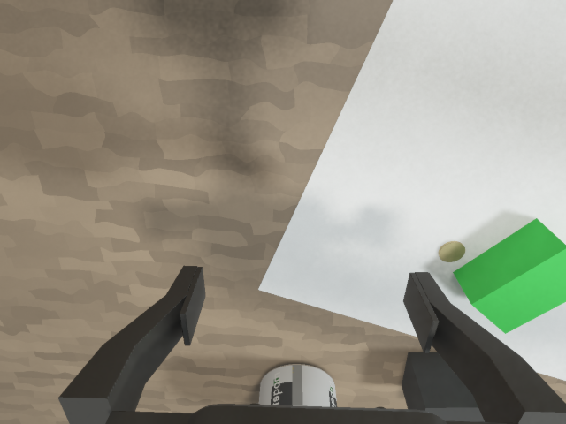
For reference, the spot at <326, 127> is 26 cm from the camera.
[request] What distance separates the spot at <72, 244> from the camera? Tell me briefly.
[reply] 32.3 cm.
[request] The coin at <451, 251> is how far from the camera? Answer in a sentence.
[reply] That's 31.2 cm.
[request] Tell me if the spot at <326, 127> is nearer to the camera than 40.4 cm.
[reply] Yep.
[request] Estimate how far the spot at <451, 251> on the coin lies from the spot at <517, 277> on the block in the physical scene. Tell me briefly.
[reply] 5.2 cm
